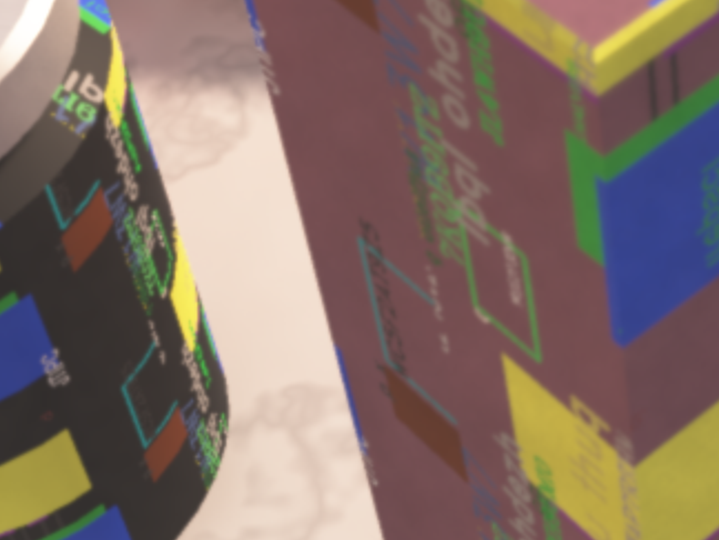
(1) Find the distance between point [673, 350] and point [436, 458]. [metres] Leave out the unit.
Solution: 0.073
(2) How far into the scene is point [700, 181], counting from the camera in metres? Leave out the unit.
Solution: 0.23
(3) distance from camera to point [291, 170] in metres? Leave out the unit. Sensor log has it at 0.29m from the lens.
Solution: 0.29
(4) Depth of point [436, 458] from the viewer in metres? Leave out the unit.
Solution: 0.31
